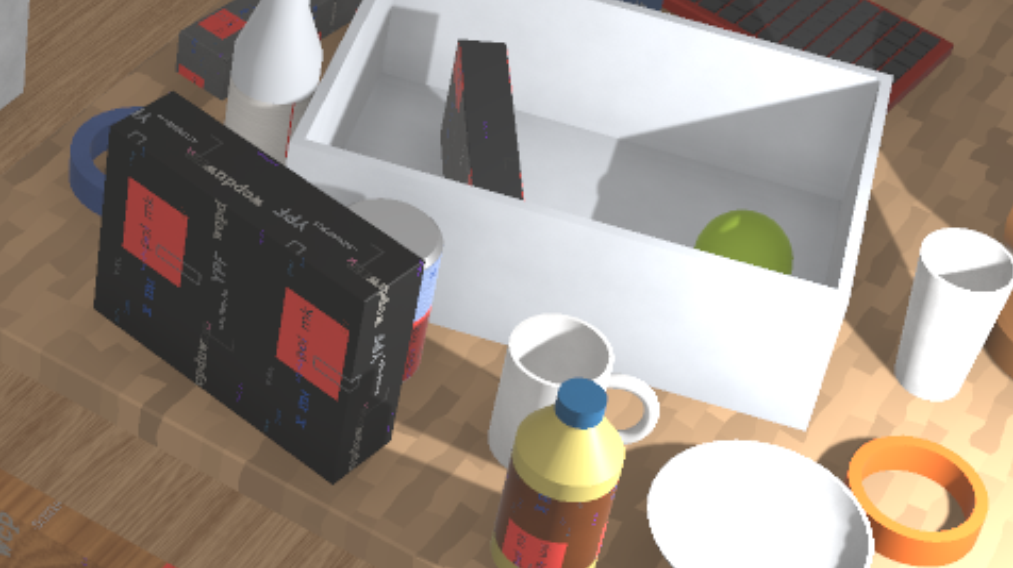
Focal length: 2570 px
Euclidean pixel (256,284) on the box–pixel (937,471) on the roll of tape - 0.5 m
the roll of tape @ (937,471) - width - 0.1 m
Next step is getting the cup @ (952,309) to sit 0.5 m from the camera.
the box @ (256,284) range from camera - 1.6 m
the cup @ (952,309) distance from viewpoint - 1.7 m
